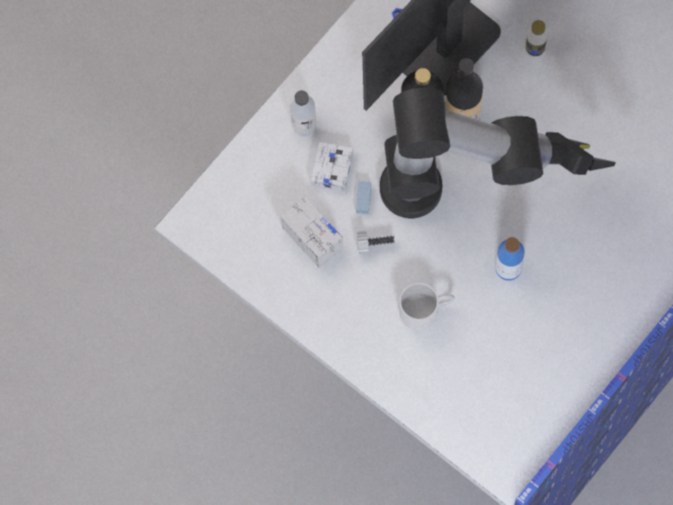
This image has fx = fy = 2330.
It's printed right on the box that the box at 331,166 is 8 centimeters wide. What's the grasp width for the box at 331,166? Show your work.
Actual span = 8.0 cm, as given
No estimate is needed, so the answer is 8.0 cm.
